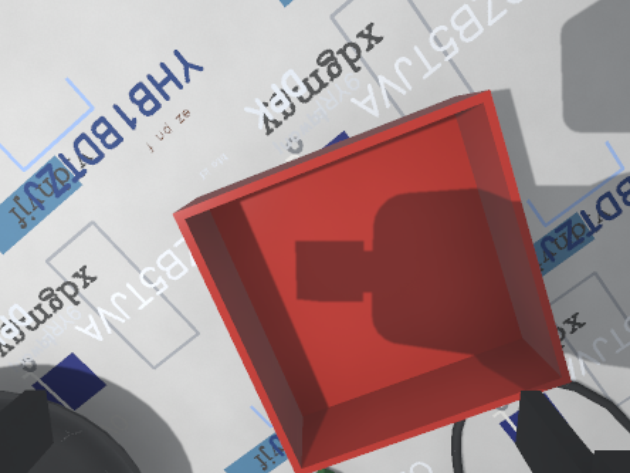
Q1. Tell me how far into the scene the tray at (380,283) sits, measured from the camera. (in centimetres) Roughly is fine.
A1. 23 centimetres, roughly.

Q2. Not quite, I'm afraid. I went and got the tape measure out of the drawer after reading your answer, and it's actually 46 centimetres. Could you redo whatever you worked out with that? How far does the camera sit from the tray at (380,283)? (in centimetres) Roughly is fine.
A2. It's 46 centimetres, as stated.

